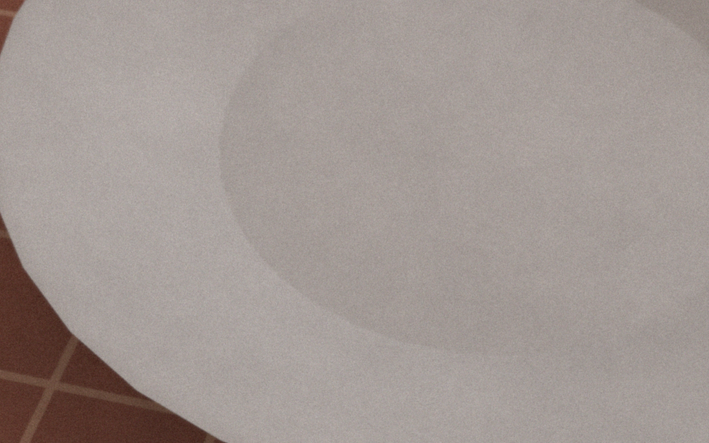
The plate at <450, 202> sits 27.2 cm from the camera.
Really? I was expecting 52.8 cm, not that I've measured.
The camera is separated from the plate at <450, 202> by 27.2 cm.
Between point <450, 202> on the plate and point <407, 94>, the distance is 3.3 cm.
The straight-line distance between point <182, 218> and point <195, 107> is 3.3 cm.
